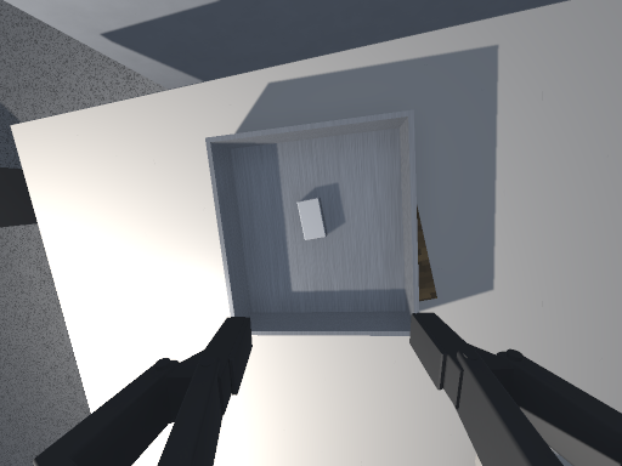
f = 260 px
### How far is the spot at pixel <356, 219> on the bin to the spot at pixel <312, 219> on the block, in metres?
0.071 m

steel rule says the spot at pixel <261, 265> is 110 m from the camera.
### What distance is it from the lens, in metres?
110 m can't be right. It looks like about 0.457 m.

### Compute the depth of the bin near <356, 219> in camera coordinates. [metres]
0.419 m

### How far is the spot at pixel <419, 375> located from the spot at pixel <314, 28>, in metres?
0.876 m

